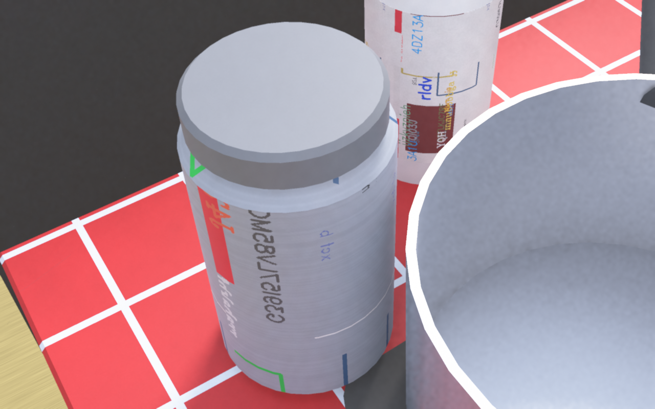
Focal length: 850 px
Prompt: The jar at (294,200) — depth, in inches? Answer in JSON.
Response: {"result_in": 9.8}

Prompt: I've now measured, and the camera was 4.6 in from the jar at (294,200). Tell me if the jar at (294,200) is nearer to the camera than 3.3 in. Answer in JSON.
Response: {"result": false}

